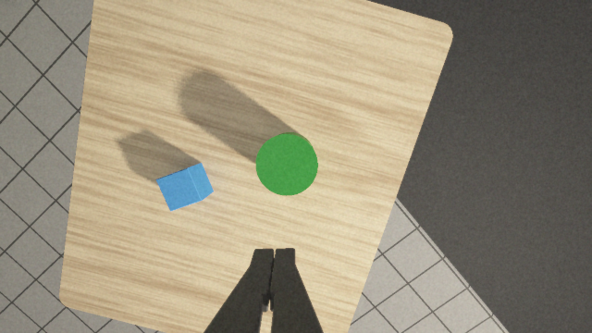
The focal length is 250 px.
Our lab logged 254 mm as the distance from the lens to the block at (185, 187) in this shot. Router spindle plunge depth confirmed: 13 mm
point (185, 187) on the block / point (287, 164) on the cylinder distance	112 mm
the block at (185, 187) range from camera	254 mm
